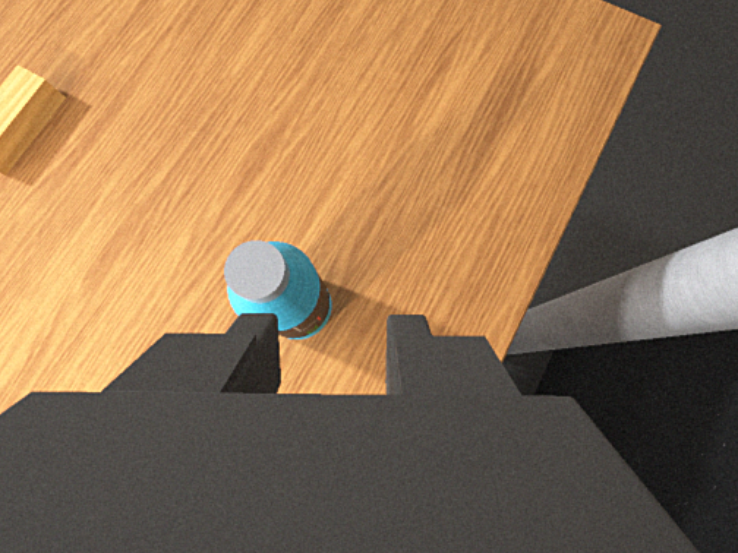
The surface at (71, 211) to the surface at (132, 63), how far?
0.144 meters
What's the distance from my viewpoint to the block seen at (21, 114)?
0.345 meters
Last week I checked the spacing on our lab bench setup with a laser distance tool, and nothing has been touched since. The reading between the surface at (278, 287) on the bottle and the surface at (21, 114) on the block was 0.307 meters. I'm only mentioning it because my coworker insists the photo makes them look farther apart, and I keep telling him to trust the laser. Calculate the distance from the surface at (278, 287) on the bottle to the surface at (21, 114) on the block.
0.307 meters
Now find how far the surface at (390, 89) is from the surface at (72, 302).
0.314 meters
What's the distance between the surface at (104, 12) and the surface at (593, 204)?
1.344 meters
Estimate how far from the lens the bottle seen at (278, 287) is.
0.209 meters
